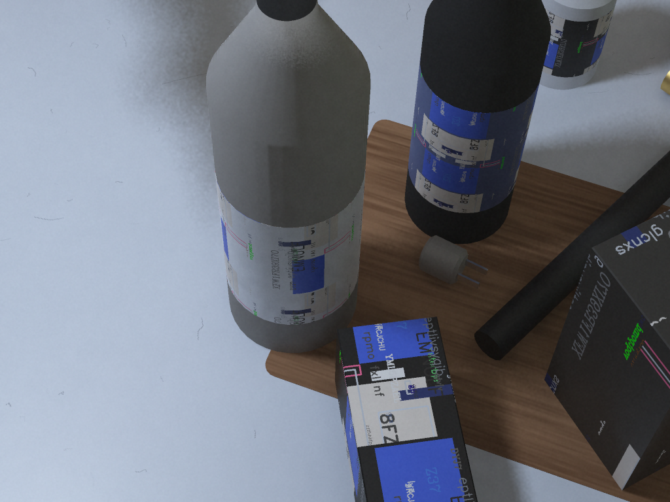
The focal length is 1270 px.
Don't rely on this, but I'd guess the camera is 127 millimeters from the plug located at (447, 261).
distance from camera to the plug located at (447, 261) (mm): 860
